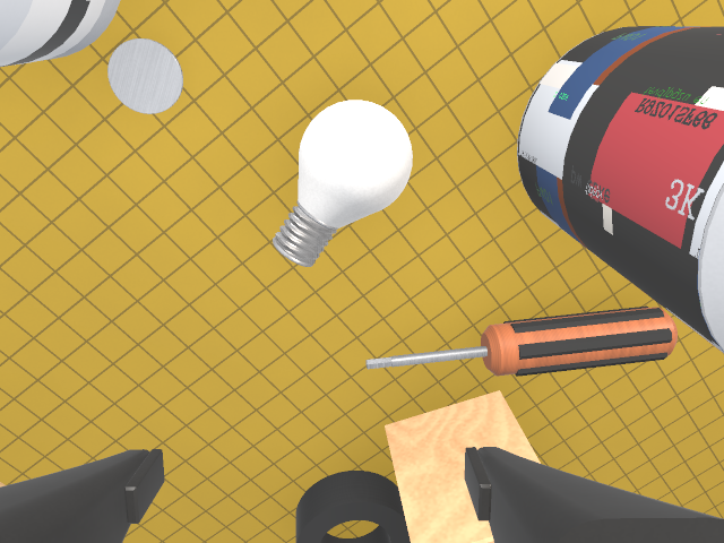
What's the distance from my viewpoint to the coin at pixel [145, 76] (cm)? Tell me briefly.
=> Approximately 18.4 cm.
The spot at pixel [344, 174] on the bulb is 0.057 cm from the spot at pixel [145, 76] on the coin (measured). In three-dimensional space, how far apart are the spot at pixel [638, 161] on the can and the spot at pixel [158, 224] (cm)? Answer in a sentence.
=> I'd say 15.5 cm.
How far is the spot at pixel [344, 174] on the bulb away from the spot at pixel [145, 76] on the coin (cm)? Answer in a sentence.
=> About 7.4 cm, going by the photo. Is 0.057 cm a typo?
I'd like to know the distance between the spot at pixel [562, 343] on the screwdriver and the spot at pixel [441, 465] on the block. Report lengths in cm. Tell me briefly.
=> About 6.6 cm, straight-line.
